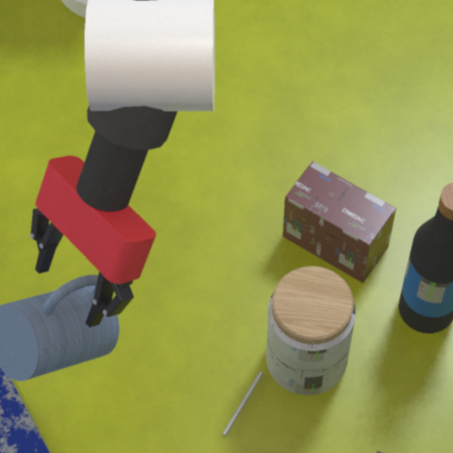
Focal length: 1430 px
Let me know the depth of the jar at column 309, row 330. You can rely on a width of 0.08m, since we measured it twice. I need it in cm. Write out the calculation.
Actual span = 8.0 cm, as given
Endpoints: (268, 323), (351, 337)
Apparent span = sqrt((351 - 268)^2 + (337 - 323)^2) = 84 px
Distance from the camera = focal length * actual span / apparent span = 1430 * 8.0 / 84 = 136.2 cm
